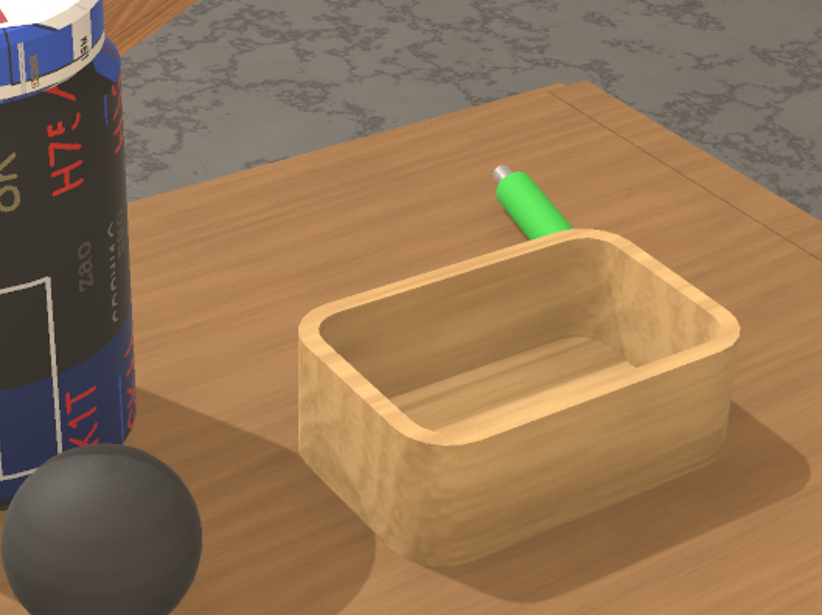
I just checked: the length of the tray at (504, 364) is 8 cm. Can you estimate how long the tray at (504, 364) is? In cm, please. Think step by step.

True size = 8.0 cm, as given
Answer: 8.0 cm
